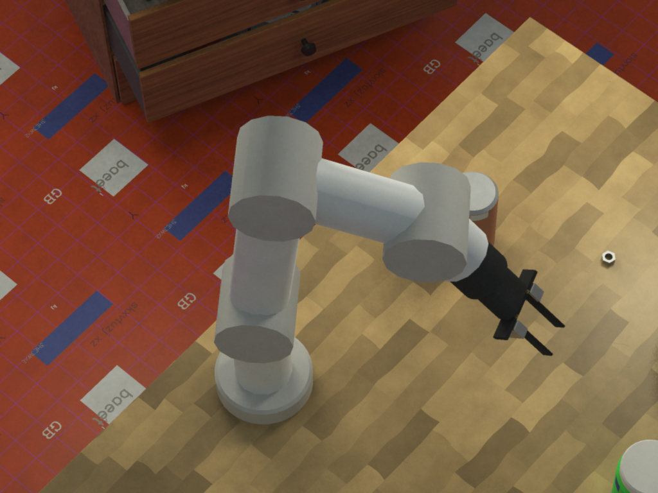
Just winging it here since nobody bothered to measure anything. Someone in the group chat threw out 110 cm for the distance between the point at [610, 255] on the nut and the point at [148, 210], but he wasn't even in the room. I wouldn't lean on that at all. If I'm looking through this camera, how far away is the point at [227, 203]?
approx. 399 cm
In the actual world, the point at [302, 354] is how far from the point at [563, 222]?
approx. 41 cm
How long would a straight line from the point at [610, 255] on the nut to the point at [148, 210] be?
approx. 129 cm
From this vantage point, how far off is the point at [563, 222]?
approx. 293 cm
